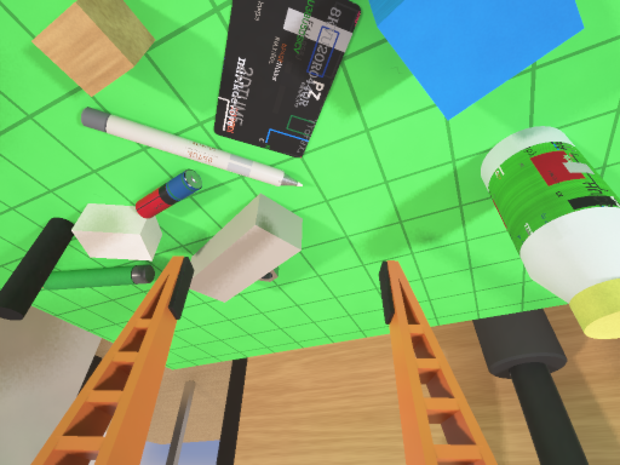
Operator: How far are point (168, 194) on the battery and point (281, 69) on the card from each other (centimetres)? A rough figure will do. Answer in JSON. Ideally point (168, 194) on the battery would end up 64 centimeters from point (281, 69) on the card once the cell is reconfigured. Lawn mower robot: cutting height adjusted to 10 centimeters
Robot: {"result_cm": 11}
